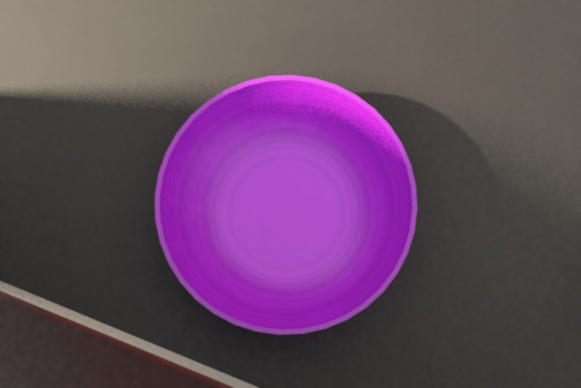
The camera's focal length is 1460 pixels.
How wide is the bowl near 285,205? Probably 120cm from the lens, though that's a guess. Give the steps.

Depth: about 90.1 cm
Opposite edges: (170, 145), (401, 265)
Span in the image = sqrt((401 - 170)^2 + (265 - 145)^2) = 260 px
Physical span = depth * span in the image / focal length = 90.1 * 260 / 1460 = 16.0 cm
